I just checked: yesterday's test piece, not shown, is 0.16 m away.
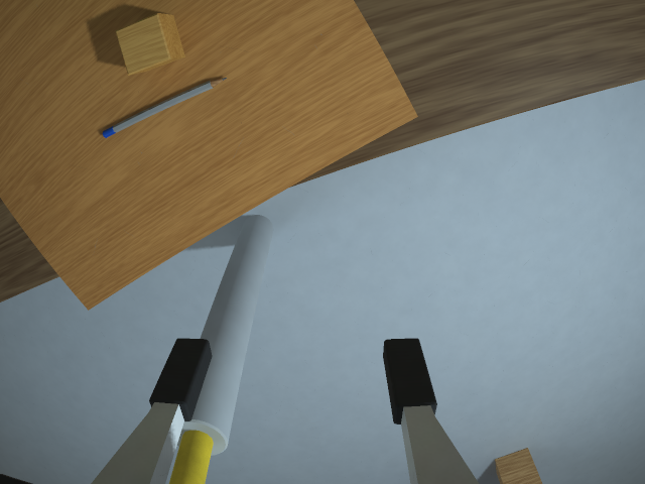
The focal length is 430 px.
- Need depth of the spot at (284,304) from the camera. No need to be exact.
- 1.34 m
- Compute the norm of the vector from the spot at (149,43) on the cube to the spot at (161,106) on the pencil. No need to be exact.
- 0.07 m
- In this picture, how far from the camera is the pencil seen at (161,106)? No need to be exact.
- 0.37 m
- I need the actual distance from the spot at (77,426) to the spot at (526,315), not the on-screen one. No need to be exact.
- 2.01 m
